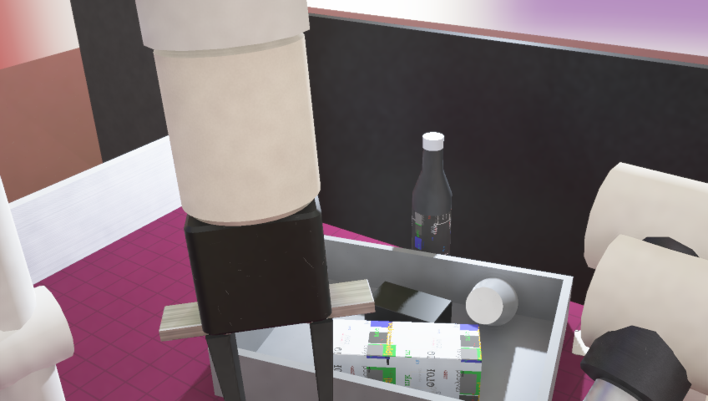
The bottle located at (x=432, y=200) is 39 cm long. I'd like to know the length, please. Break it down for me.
Actual size = 39.0 cm (your figure)
So the length is 39.0 cm.
